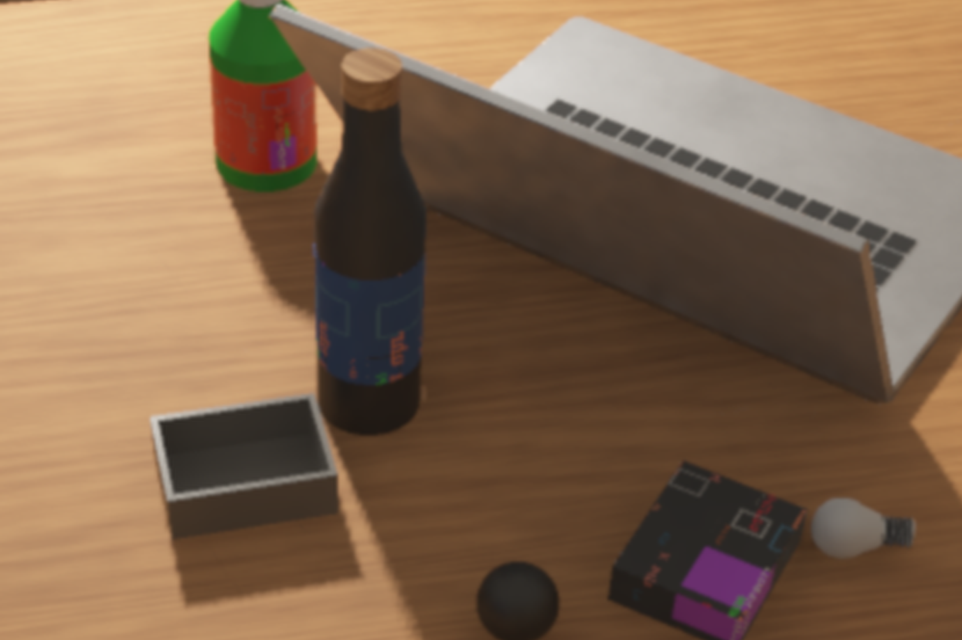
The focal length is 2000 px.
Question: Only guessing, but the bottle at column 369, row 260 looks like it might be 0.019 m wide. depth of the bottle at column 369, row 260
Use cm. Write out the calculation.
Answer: True size ≈ 5.8 cm
Edges: (316, 242), (425, 242)
Apparent size = 425 - 316 = 109 px
Distance from the camera = focal length · true size / apparent size = 2000 · 5.8 / 109 = 106.4 cm
